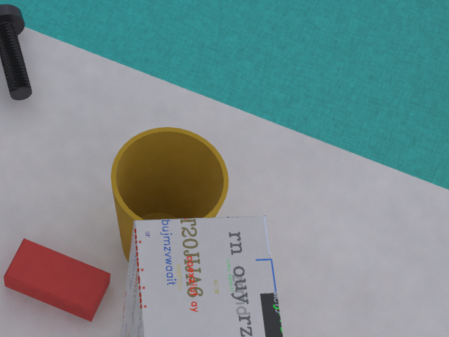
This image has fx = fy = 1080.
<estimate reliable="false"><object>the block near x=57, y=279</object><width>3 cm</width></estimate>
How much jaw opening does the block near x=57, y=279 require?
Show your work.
Depth ≈ 69.4 cm
Opposite edges: (47, 303), (66, 256)
Size in the image = √((66 - 47)² + (303 - 256)²) = 51 px
Actual size = depth · size in the image / focal length = 69.4 · 51 / 1080 = 3.3 cm
